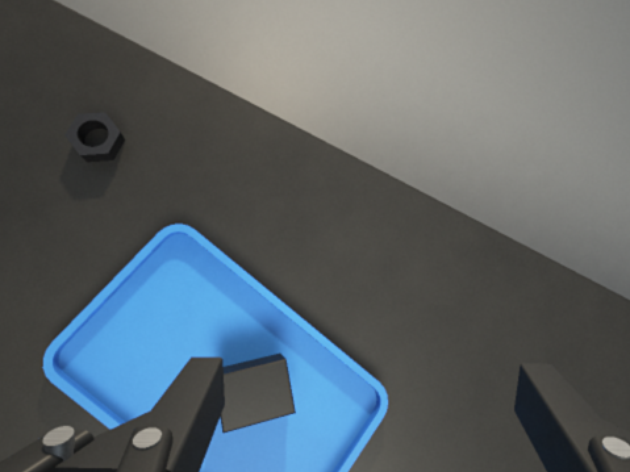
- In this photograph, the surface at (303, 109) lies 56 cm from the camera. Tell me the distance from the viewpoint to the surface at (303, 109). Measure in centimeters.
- 56 cm
